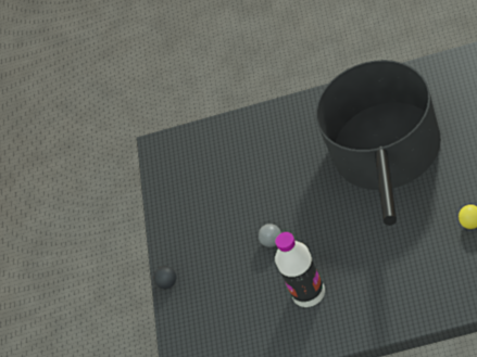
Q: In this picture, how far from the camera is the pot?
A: 296 cm
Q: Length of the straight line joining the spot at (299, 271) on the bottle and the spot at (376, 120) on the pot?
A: 40 cm
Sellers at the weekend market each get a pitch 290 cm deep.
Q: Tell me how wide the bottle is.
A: 5 cm
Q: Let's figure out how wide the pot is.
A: 21 cm
